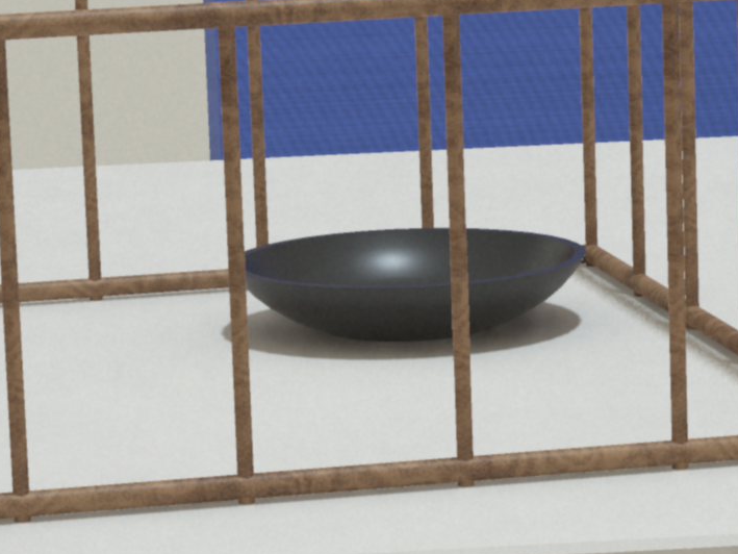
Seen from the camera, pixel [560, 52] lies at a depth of 1.917 m.
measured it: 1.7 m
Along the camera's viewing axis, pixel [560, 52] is 1.7 m out.
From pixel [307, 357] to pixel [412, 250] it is 0.076 m.
